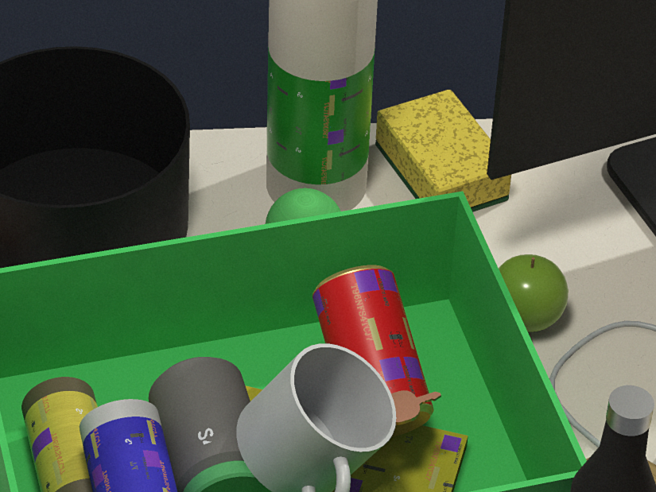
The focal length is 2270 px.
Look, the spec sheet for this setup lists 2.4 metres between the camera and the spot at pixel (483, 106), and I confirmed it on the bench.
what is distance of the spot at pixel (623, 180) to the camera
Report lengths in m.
about 1.98 metres
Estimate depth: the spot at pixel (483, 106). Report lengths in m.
2.4 metres
